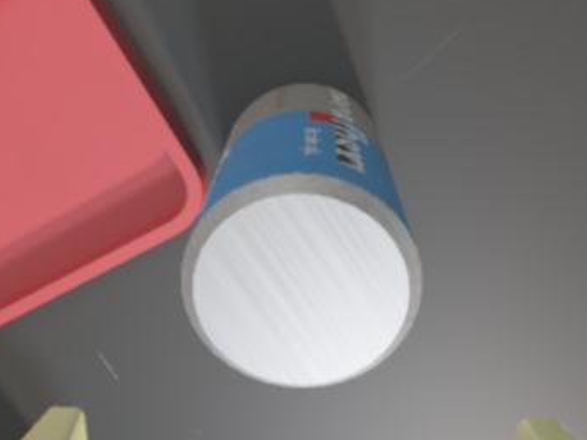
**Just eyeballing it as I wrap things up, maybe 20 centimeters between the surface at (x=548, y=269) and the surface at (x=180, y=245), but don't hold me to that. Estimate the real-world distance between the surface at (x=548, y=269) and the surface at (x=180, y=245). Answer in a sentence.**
The straight-line distance between the surface at (x=548, y=269) and the surface at (x=180, y=245) is 16.8 centimeters.

